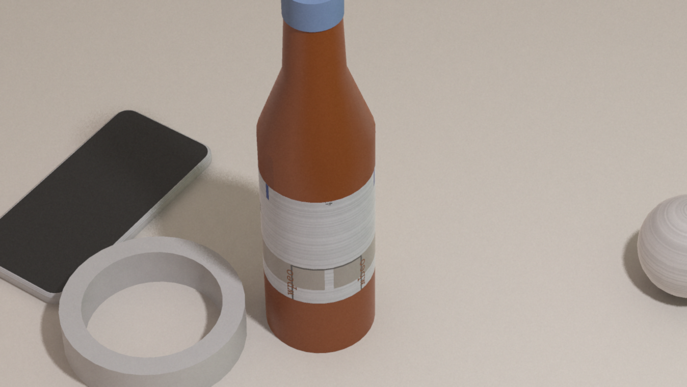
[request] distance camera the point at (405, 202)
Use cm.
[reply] 119 cm
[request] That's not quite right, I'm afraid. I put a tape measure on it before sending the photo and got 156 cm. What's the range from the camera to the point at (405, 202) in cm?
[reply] 156 cm
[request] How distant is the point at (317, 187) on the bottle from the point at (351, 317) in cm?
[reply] 14 cm
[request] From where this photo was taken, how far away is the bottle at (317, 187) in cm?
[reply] 134 cm
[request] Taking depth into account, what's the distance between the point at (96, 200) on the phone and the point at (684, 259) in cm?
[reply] 44 cm
